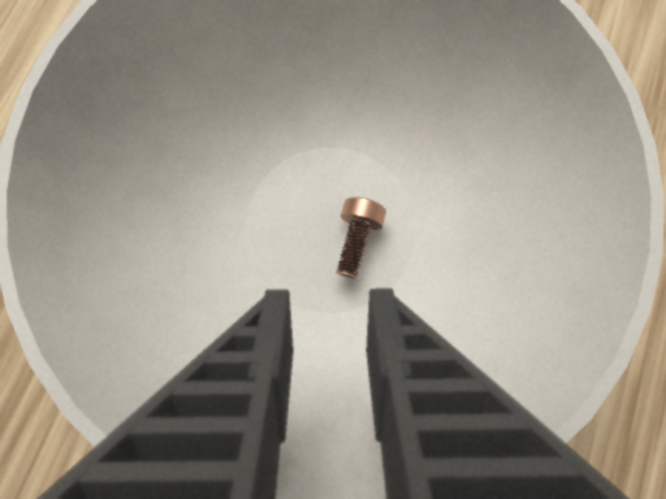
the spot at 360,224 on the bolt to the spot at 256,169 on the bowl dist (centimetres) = 4.6
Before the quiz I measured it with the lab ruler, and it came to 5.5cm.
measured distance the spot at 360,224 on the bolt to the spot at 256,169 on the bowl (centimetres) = 5.5
